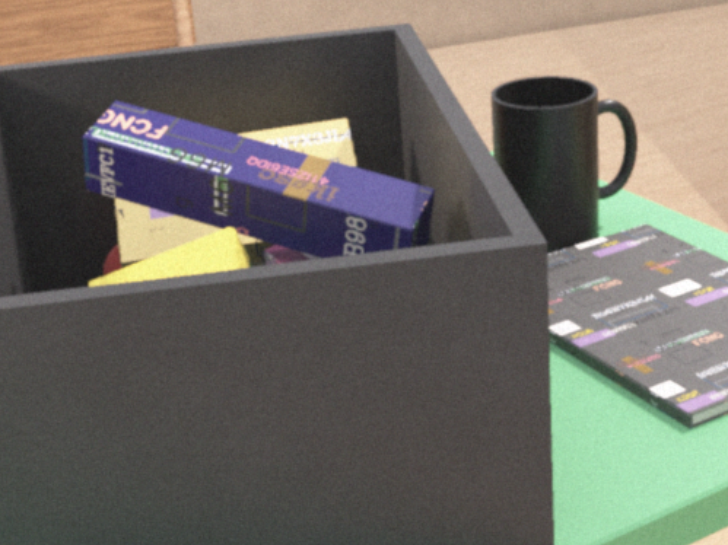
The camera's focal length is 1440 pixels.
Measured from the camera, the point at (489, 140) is 368.9 cm away.
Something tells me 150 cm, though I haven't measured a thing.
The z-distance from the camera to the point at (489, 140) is 368.9 cm.
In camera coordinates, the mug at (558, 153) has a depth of 100.4 cm.
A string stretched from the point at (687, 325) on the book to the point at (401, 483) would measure 29.7 cm.
